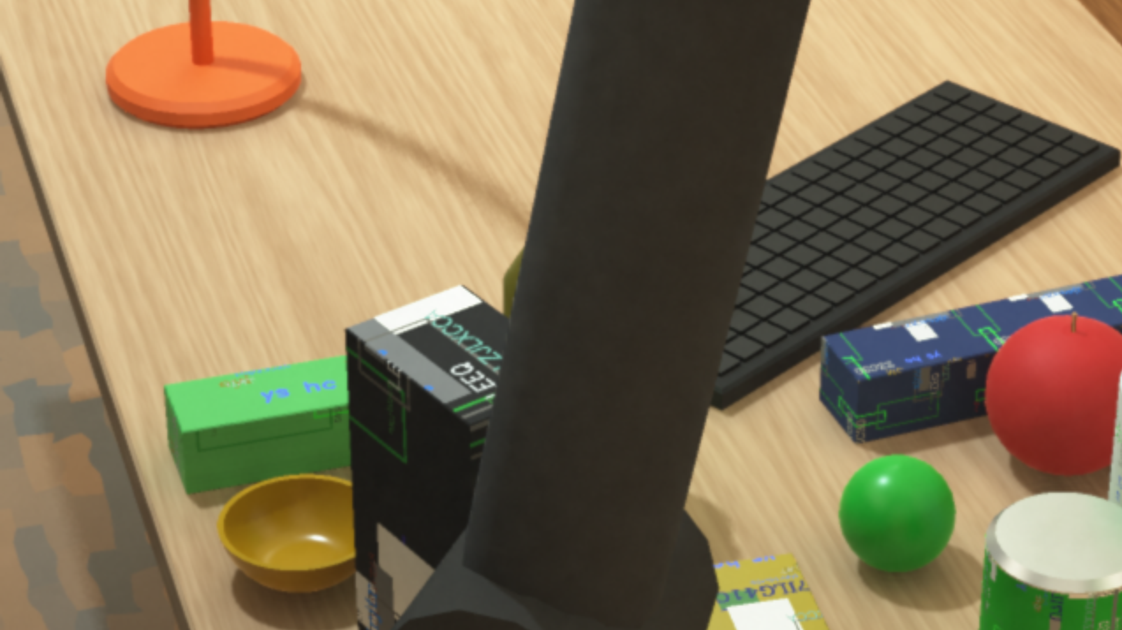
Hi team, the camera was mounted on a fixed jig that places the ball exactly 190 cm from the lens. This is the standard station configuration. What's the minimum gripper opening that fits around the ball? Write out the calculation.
Depth = 190.0 cm, as given
Opposite edges: (839, 512), (955, 512)
Apparent span = 955 − 839 = 116 px
Focal length ≈ 3360 px
Real span = depth × apparent span / focal length = 190.0 × 116 / 3360 = 6.6 cm
